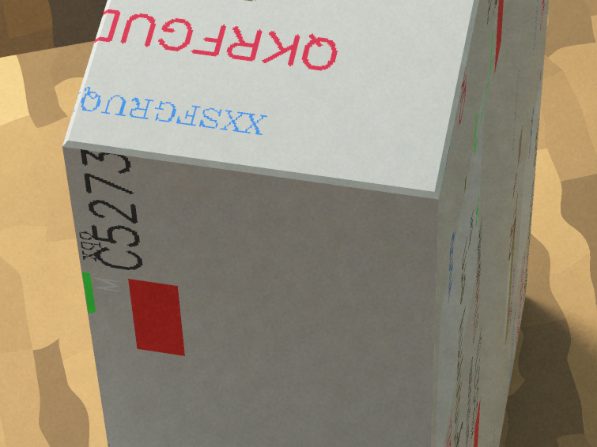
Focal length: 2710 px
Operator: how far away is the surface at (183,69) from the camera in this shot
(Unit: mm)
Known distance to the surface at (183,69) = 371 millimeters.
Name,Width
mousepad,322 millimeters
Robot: 371 millimeters.
